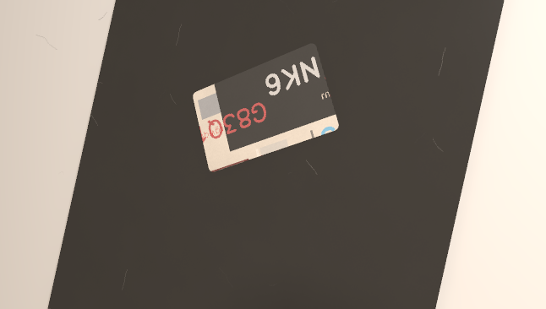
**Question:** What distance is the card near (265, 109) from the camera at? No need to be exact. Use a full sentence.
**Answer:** In camera coordinates, the card near (265, 109) has a depth of 29cm.

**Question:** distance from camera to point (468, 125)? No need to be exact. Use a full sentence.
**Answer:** Point (468, 125) is at a depth of 25cm.

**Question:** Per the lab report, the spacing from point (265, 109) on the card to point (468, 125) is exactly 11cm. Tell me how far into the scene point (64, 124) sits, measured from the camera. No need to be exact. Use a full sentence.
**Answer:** Point (64, 124) is at a depth of 35cm.

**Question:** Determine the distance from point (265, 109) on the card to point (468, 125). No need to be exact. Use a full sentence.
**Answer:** The Euclidean distance from point (265, 109) on the card to point (468, 125) measures 11cm.

